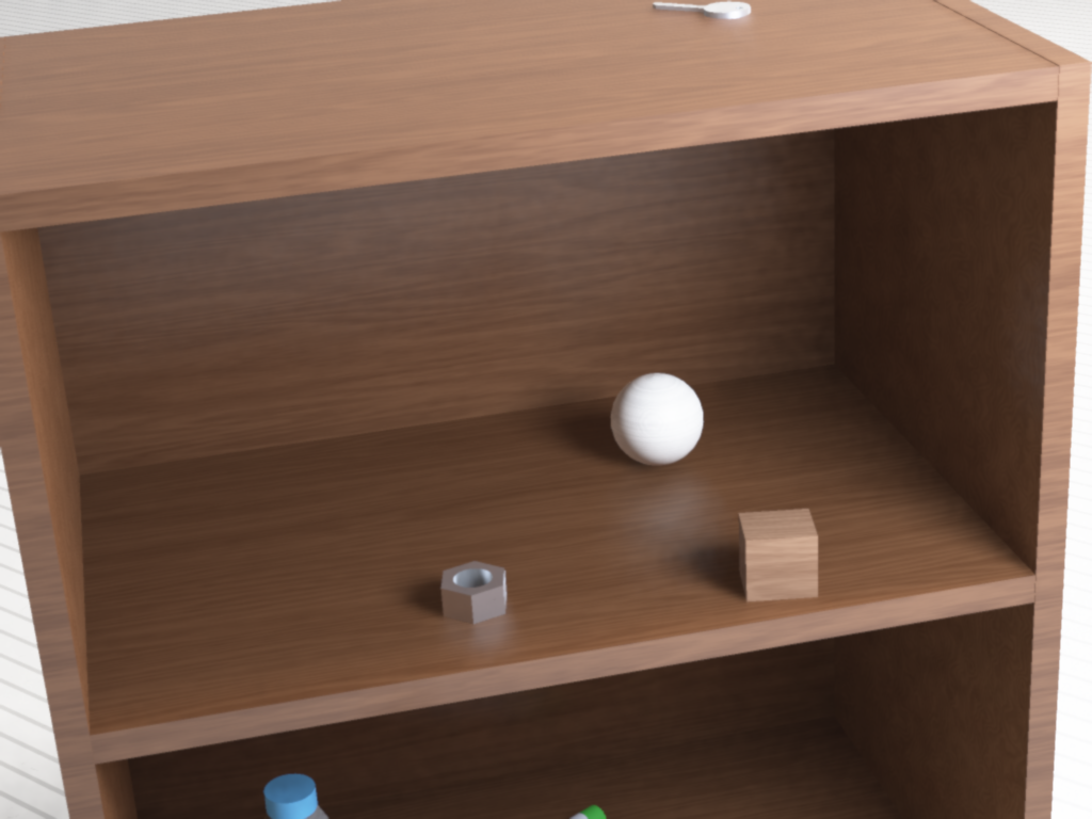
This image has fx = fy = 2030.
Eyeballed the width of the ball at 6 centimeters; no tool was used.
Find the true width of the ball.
roughly 5.3 centimeters
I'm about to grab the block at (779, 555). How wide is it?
roughly 4 centimeters
